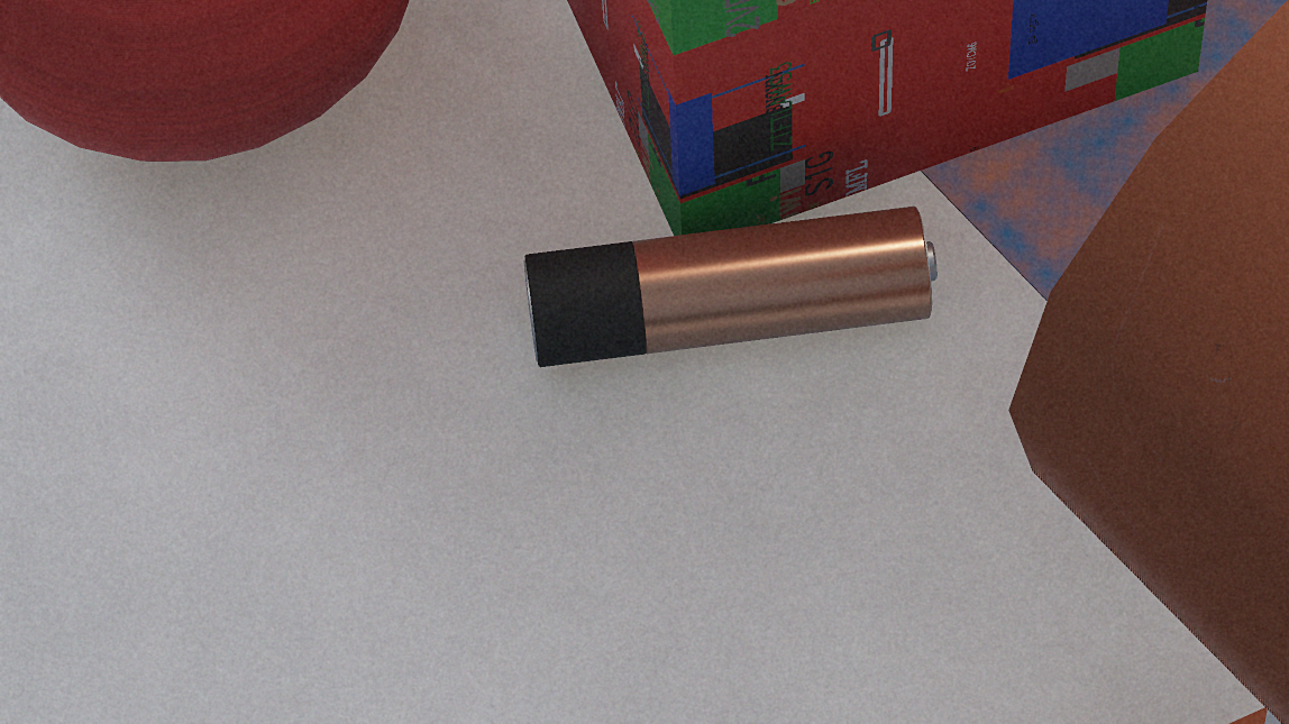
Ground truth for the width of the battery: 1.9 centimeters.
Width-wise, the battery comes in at 1.9 centimeters.
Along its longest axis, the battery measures 6.8 centimeters.
